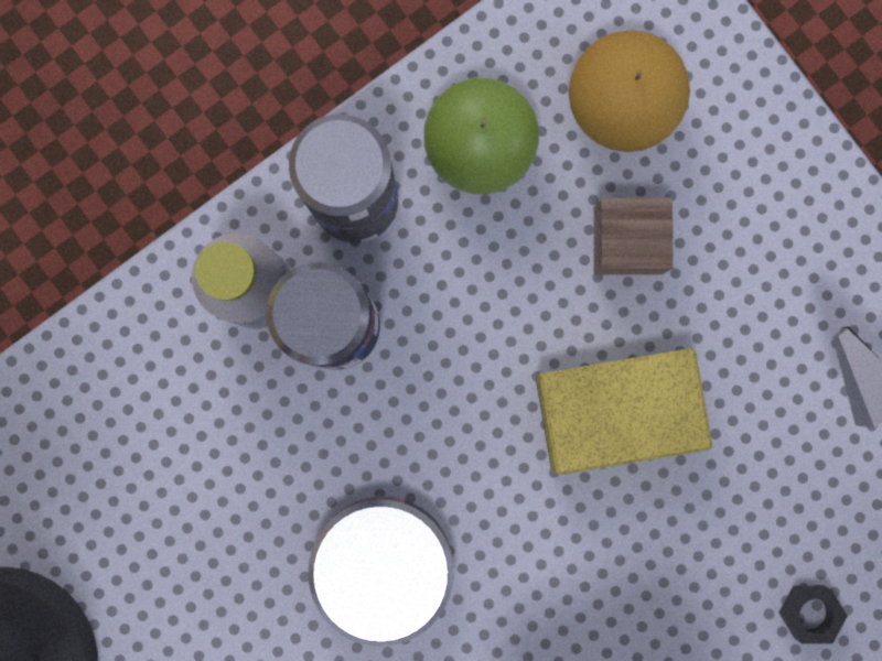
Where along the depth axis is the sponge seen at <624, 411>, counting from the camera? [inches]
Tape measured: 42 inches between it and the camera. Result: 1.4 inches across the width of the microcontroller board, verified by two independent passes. 42 inches
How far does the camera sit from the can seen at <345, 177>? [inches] Approx. 37 inches
